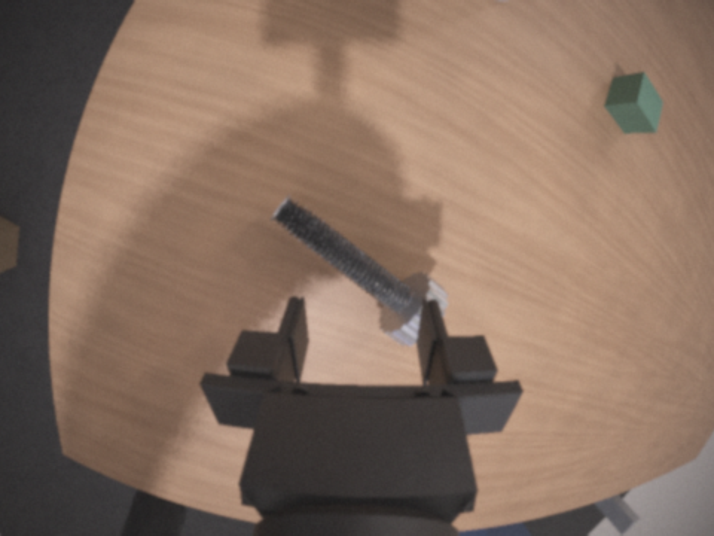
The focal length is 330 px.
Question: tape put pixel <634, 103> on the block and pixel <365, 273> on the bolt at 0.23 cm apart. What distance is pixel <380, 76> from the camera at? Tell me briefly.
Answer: About 0.155m.

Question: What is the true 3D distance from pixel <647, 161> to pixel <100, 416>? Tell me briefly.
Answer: Just about 0.498m.

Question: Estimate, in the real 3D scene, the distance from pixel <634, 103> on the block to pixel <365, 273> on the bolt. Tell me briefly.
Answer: I think there's been a mix-up: it looks like 0.226m, not 0.23 cm.

